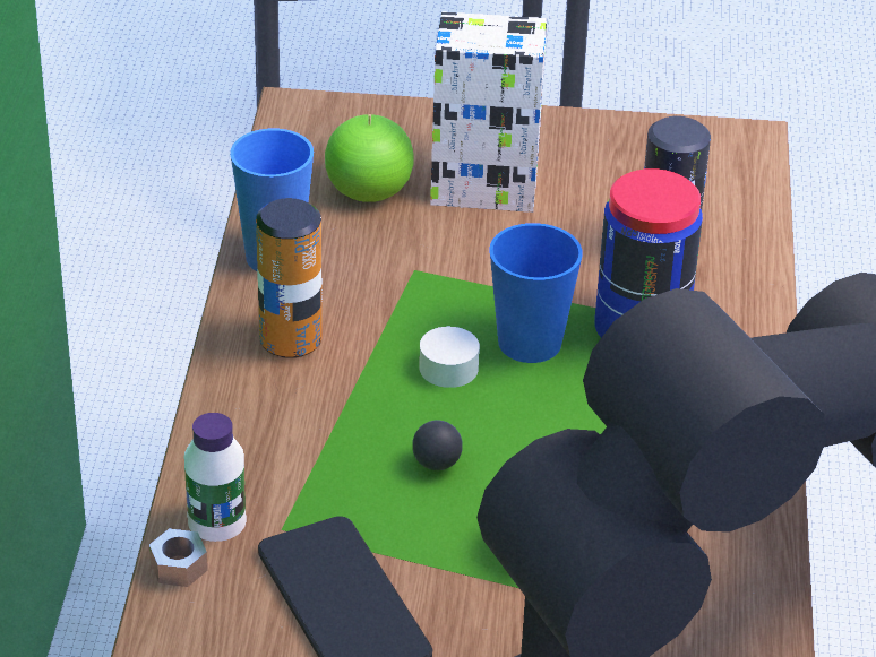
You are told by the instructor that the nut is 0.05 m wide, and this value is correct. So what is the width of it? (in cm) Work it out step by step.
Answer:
True size ≈ 5.0 cm (given)
Answer: 5.0 cm
